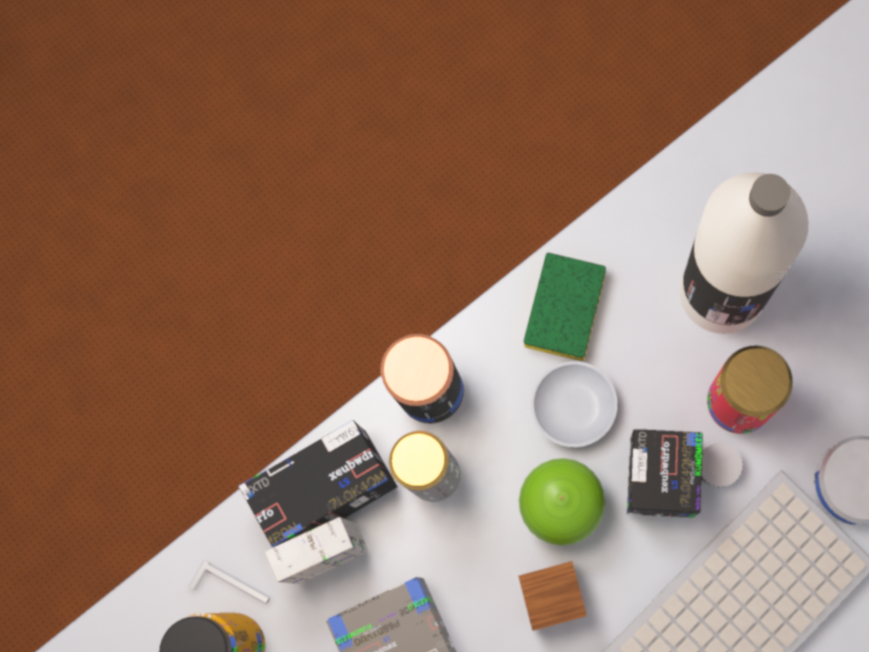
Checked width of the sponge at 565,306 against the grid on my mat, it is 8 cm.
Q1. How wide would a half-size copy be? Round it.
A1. 4 cm

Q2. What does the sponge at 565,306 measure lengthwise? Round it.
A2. 13 cm

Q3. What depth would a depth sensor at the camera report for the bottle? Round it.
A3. 131 cm

